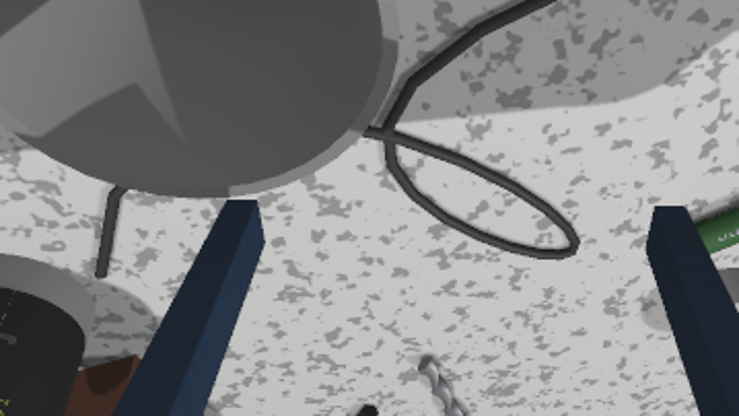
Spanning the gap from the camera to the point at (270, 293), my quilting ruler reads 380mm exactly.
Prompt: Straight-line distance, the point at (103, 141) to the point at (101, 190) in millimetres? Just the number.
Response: 148

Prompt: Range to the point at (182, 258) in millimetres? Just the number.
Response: 357

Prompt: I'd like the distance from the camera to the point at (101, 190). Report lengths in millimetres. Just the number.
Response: 323

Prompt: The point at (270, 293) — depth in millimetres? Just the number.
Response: 380

